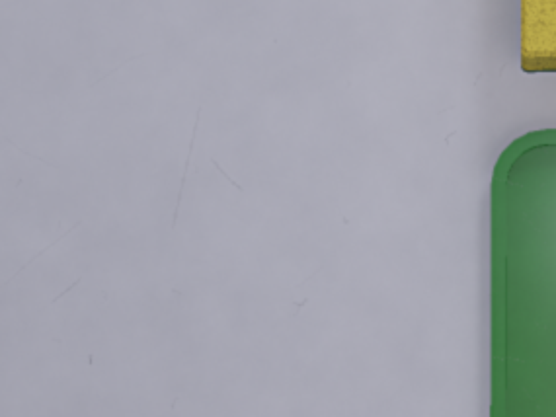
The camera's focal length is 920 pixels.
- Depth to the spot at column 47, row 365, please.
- 17.3 inches
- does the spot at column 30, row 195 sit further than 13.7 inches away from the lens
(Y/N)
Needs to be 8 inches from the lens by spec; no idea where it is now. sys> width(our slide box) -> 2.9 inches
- Y
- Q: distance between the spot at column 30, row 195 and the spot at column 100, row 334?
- 2.9 inches
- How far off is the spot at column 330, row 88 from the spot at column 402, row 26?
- 1.6 inches
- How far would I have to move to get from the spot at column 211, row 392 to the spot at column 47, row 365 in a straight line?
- 3.2 inches
